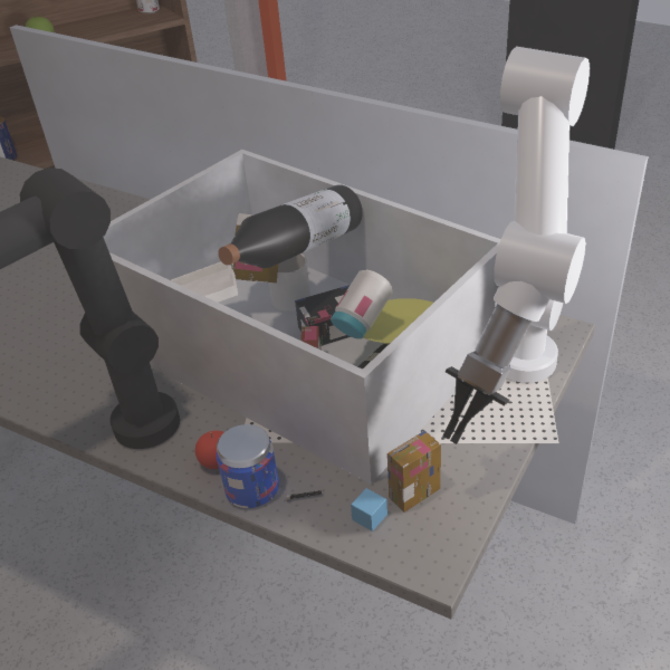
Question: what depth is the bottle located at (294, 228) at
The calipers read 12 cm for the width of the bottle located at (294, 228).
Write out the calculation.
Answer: Physical size ≈ 12.0 cm (your figure)
Edge pixels: (281, 206), (298, 254)
Size in pixels = √((298 − 281)² + (254 − 206)²) = 51 px
Focal length ≈ 810 px
Distance = focal length × physical size ÷ size in pixels = 810 × 12.0 ÷ 51 = 190.6 cm
